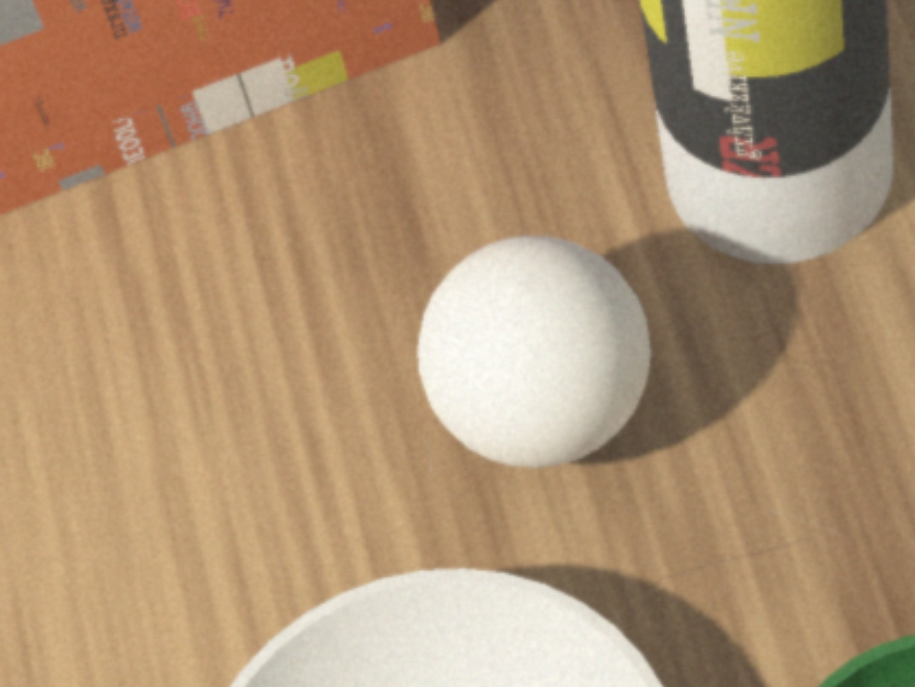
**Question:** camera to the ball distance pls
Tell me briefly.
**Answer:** Looks like 29.3 in.

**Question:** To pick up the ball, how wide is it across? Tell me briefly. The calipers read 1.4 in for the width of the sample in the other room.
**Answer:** About 2.2 in across.

